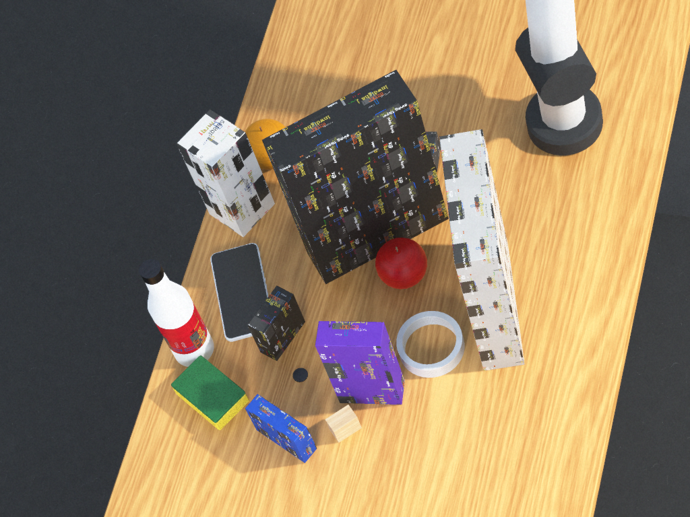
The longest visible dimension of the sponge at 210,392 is 0.1m.
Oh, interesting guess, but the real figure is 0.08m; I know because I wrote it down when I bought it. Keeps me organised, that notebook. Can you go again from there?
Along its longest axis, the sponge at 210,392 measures 0.08m.
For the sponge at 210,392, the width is 0.05m.
